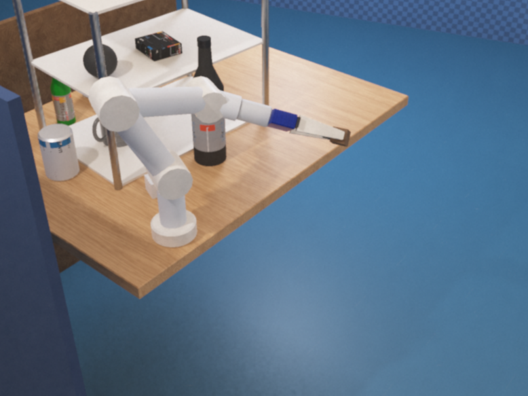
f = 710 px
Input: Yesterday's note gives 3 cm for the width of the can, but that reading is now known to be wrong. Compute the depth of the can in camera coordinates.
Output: 155 cm.
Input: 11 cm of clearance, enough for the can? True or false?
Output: True.
